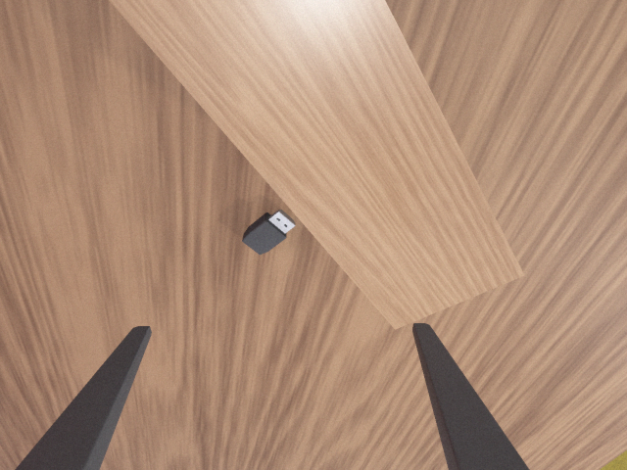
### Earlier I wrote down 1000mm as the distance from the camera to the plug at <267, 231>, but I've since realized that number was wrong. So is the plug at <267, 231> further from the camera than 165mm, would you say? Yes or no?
yes

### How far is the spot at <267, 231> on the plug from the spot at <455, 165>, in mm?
135

